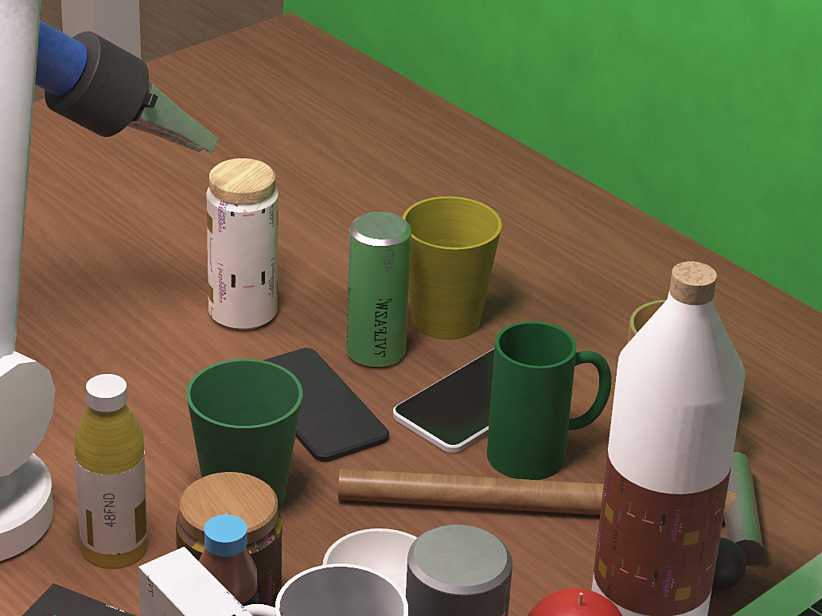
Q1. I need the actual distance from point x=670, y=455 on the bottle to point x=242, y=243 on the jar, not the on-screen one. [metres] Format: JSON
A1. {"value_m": 0.52}

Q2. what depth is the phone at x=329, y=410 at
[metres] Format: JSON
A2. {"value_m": 1.81}

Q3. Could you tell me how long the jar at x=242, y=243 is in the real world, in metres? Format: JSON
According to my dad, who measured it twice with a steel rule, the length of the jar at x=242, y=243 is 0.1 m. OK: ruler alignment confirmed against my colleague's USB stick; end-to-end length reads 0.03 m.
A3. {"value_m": 0.1}

